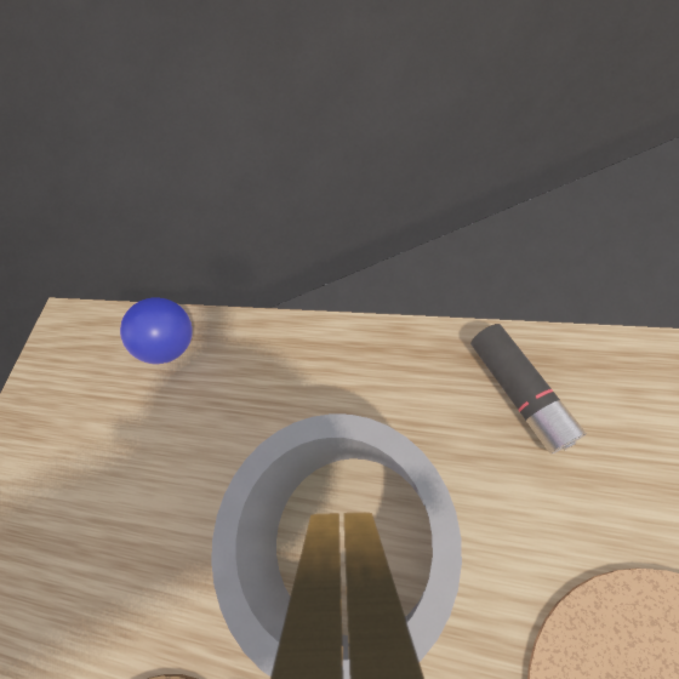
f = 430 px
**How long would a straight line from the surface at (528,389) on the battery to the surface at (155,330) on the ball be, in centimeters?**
About 19.6 centimeters.

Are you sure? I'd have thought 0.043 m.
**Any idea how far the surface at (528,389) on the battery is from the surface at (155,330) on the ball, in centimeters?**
About 19.6 centimeters.

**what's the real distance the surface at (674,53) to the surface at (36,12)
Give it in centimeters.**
About 76.5 centimeters.

